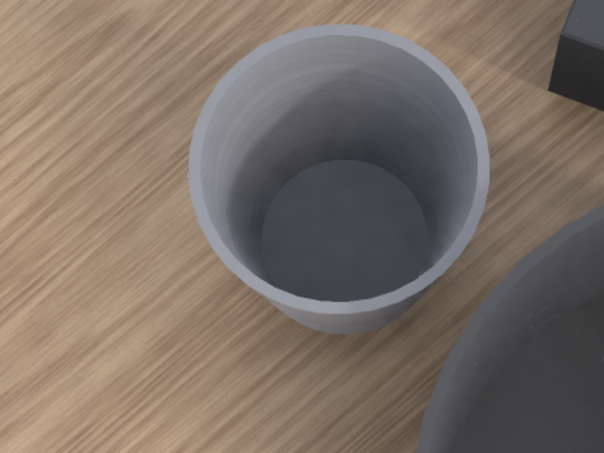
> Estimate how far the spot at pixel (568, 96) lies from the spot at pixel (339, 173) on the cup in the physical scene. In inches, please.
About 2.7 in.
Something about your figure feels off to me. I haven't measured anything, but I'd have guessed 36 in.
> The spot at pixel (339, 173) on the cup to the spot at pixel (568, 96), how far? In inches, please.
About 2.7 in.
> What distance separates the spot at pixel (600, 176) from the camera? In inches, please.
About 25.4 in.
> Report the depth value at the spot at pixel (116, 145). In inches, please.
About 25.7 in.
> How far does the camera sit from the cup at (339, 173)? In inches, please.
About 25.4 in.
